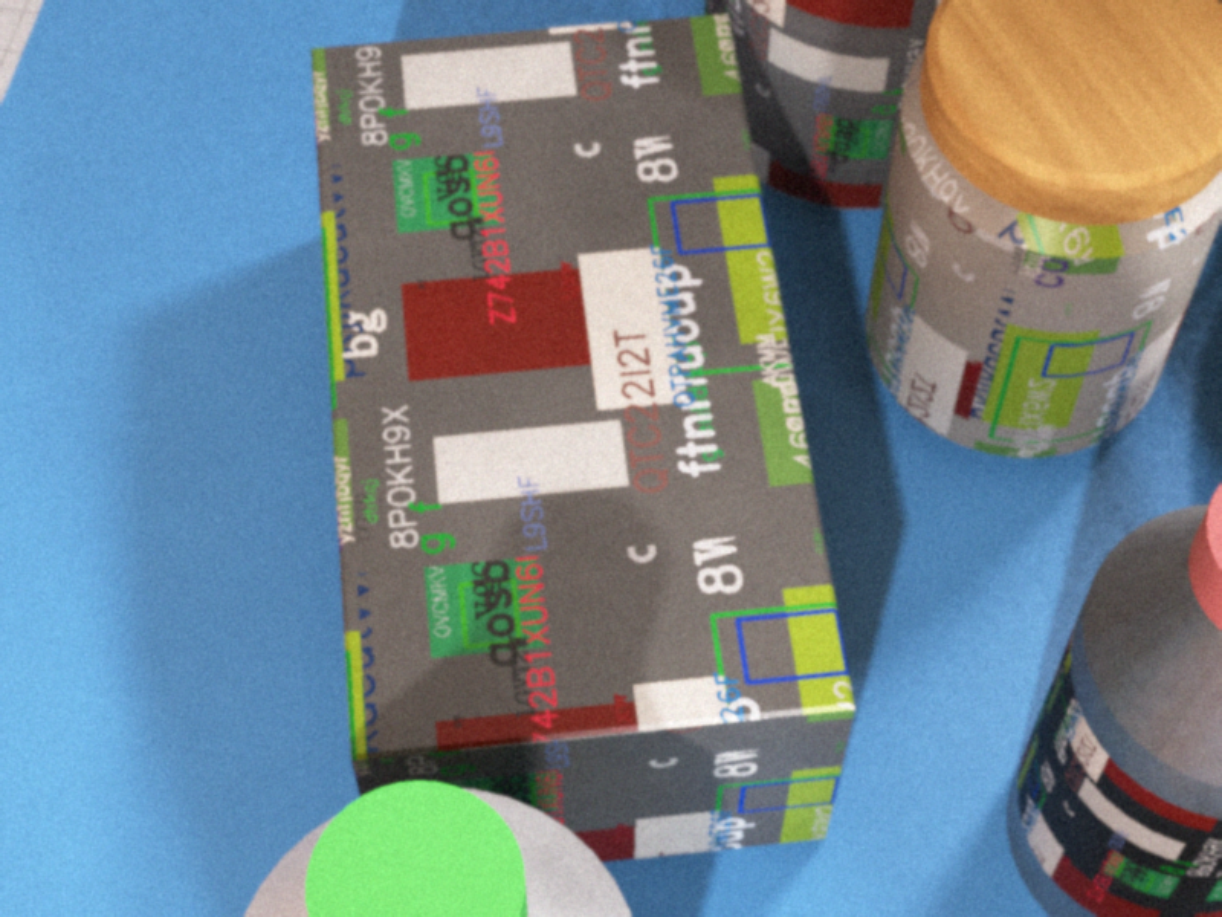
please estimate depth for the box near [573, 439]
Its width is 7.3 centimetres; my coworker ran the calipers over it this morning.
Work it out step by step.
Real size = 7.3 cm (given)
Edges: (334, 465), (801, 426)
Apparent size = sqrt((801 - 334)^2 + (465 - 426)^2) = 469 px
Focal length: about 2260 px
Depth = focal length * real size / apparent size = 2260 * 7.3 / 469 = 35.2 cm
